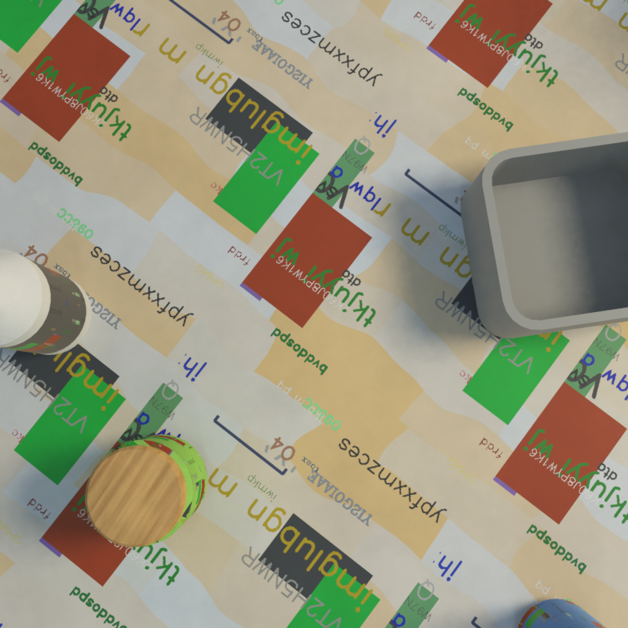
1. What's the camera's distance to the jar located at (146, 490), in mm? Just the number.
515
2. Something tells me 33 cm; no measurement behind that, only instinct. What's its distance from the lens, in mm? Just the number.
515
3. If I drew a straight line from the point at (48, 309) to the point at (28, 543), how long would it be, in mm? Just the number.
212
